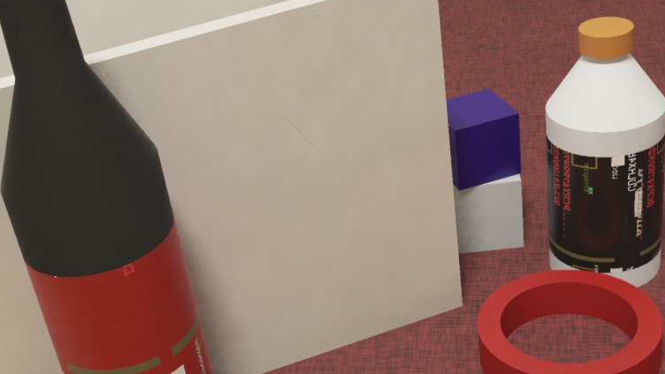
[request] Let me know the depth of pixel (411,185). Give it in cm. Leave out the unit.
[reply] 61.4
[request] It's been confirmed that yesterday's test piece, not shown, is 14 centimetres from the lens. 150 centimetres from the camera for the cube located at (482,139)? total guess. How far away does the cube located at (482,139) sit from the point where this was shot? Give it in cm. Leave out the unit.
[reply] 67.8
